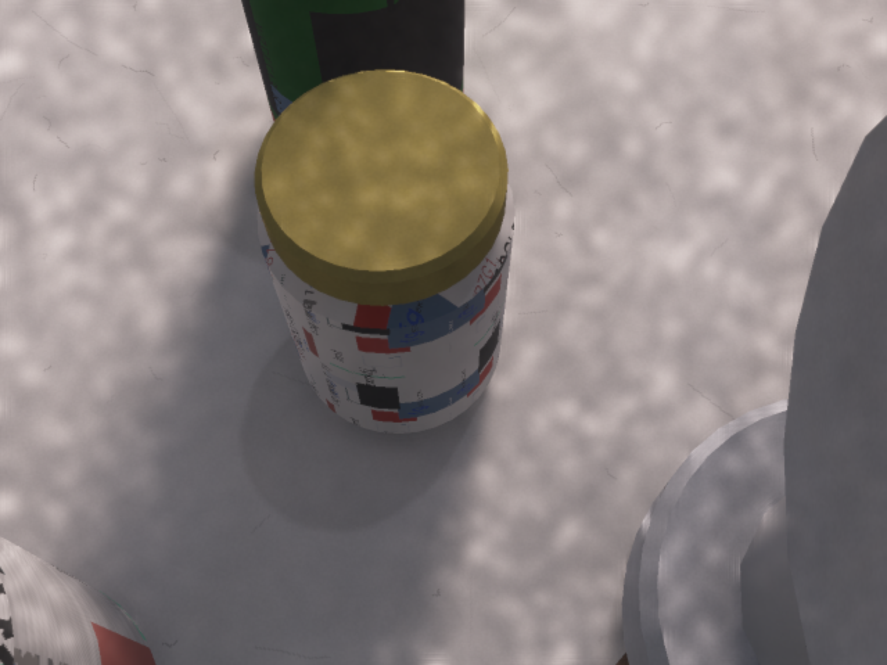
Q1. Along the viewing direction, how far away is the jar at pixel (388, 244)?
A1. 8.5 inches.

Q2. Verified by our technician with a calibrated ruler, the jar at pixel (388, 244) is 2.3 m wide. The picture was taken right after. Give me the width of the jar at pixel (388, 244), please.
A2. I think there's been a mix-up: it looks like 2.3 inches, not 2.3 m.

